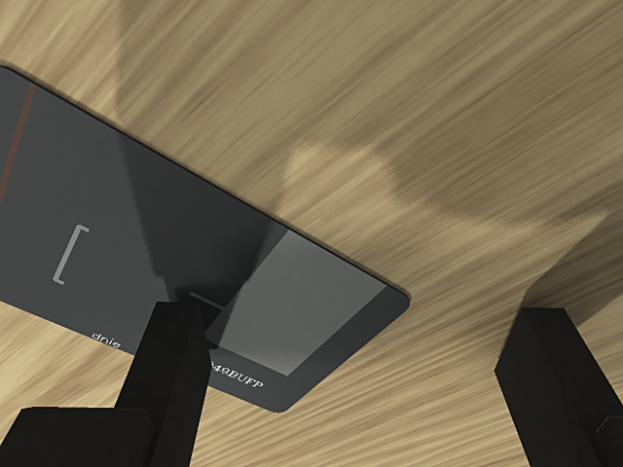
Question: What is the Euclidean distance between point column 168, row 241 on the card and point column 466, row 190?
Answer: 5.7 centimetres

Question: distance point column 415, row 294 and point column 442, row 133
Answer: 3.6 centimetres

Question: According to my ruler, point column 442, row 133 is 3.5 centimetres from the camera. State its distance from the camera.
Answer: 3.5 centimetres

